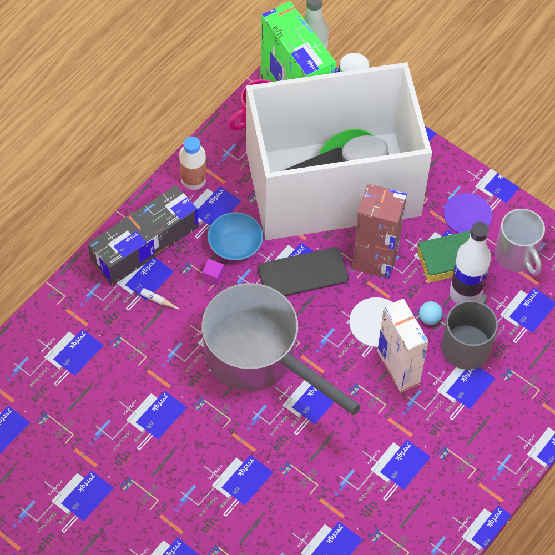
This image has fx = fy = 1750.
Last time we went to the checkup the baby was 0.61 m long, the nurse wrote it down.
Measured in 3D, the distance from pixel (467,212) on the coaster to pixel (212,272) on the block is 0.5 m.
